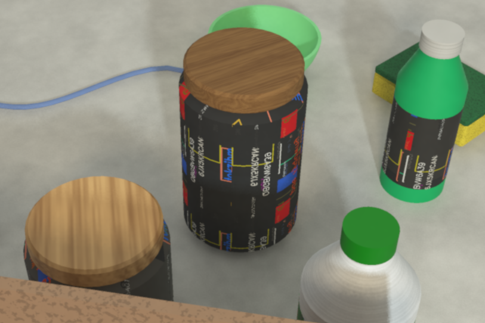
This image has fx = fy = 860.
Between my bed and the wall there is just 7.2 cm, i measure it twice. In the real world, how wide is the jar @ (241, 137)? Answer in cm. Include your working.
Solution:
Distance from the camera ≈ 58.5 cm
Edge pixels: (181, 140), (303, 140)
Span in the image = 303 − 181 = 122 px
Actual span = distance from the camera × span in the image / focal length = 58.5 × 122 / 860 = 8.3 cm
